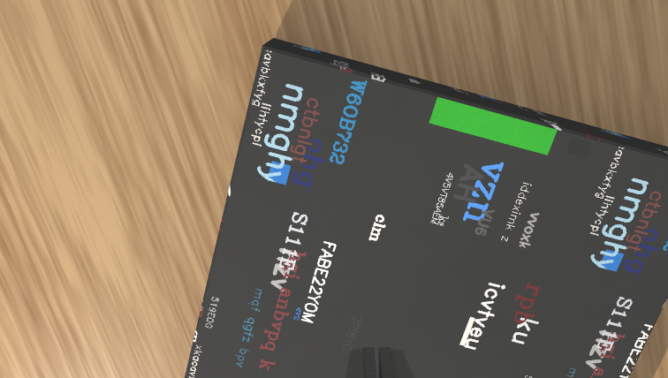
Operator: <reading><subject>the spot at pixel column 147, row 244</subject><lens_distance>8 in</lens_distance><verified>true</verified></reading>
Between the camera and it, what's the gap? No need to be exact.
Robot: 8 in.
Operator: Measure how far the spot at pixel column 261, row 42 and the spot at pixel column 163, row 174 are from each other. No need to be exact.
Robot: Approximately 2 in.
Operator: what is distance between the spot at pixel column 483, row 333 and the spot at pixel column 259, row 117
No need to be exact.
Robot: Approximately 4 in.
